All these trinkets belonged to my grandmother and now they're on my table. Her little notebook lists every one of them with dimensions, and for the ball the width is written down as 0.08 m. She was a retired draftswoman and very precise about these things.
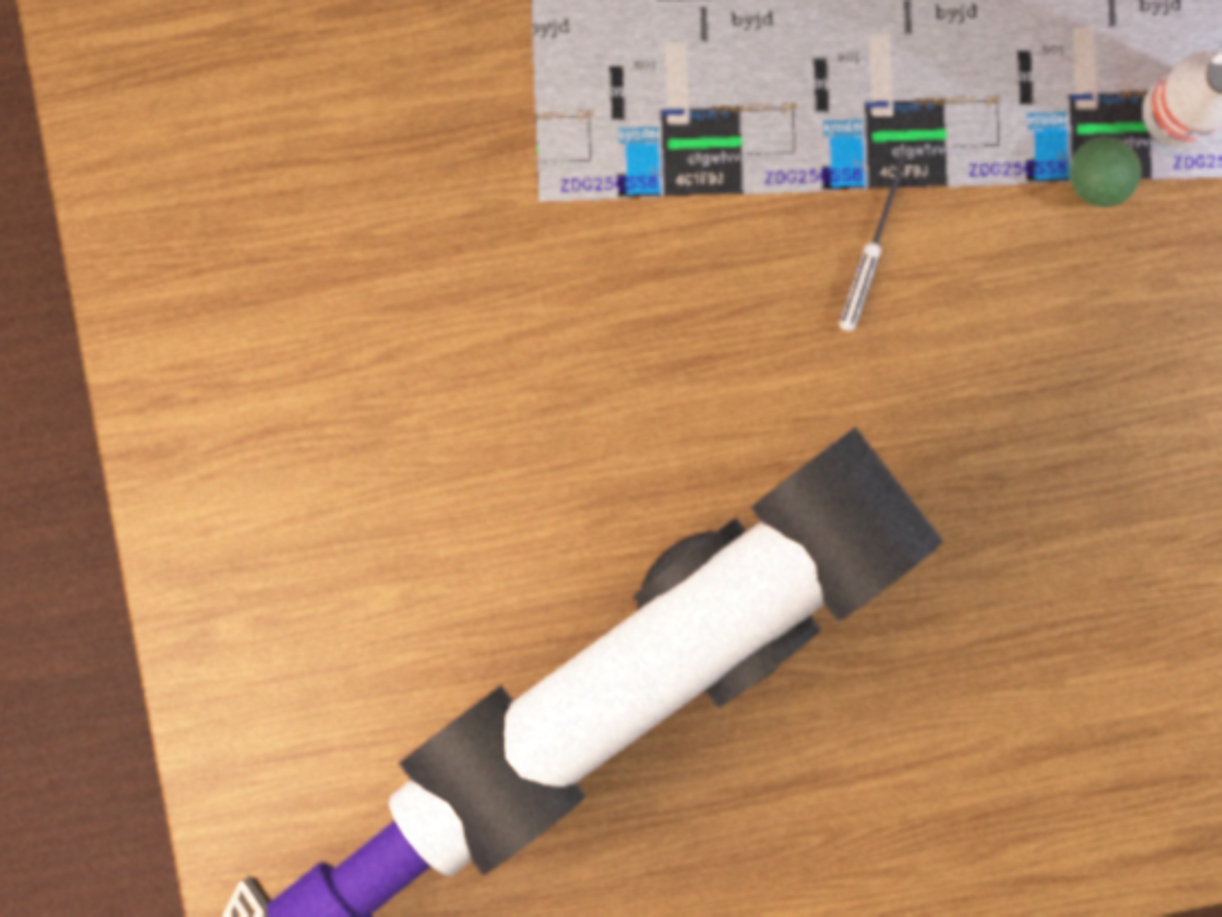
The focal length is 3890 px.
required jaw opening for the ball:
0.08 m
